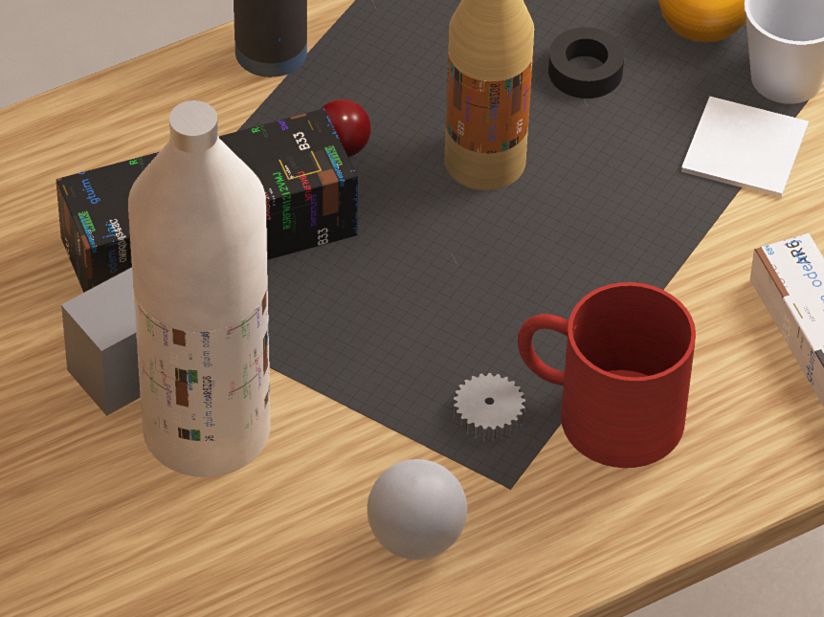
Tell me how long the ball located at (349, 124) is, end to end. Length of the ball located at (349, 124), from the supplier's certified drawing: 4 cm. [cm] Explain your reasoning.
Actual size = 4.0 cm (your figure)
Answer: 4.0 cm
